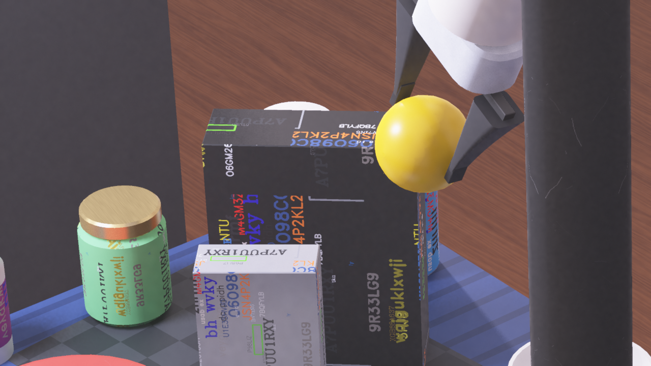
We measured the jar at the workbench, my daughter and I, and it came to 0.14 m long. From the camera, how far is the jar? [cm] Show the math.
Physical size ≈ 14.0 cm, as given
Endpoints: (118, 186), (130, 326)
Apparent size = √((130 - 118)² + (326 - 186)²) = 141 px
Focal length ≈ 2780 px
Distance from the camera = focal length · physical size / apparent size = 2780 · 14.0 / 141 = 276.0 cm
